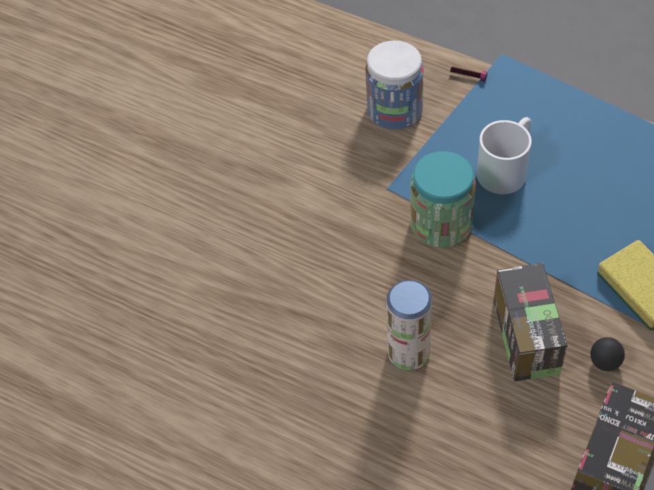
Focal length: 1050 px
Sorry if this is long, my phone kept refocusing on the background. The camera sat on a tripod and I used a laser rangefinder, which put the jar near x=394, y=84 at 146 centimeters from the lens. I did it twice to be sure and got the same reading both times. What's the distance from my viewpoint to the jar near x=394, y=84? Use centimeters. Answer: 146 centimeters
